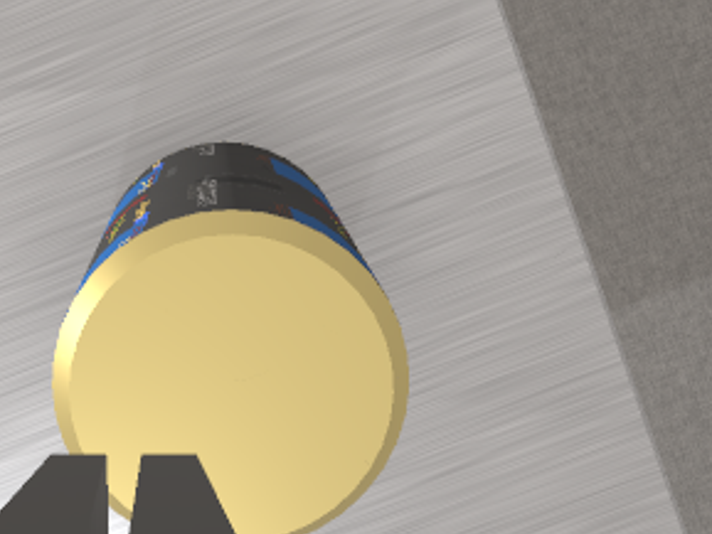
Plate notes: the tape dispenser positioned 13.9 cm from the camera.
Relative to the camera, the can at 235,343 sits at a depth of 20.3 cm.
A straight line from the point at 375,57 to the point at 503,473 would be 14.1 cm long.
